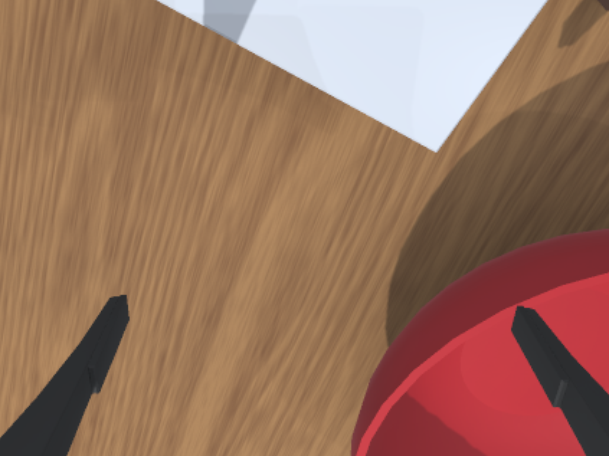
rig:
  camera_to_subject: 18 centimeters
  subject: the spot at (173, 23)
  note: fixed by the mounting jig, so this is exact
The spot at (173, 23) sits 18 centimeters from the camera.
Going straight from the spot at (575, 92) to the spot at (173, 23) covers 14 centimeters.
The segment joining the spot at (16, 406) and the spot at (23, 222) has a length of 10 centimeters.
